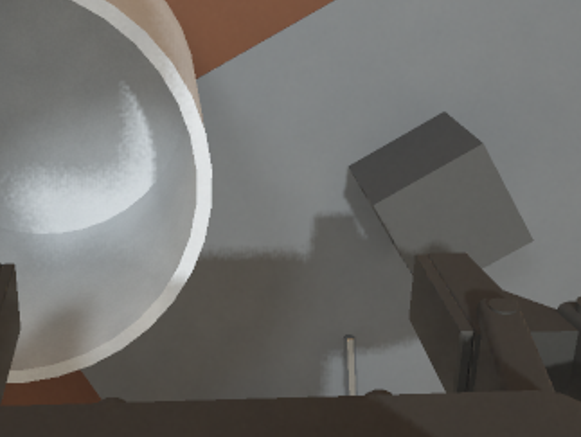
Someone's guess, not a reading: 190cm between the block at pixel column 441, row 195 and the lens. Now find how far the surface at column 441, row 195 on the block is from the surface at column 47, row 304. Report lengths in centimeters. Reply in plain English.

That's roughly 10cm.

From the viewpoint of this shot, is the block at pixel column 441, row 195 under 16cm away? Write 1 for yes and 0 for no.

0

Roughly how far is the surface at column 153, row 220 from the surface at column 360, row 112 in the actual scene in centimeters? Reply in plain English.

Close to 7cm.

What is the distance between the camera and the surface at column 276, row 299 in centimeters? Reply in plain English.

27cm.

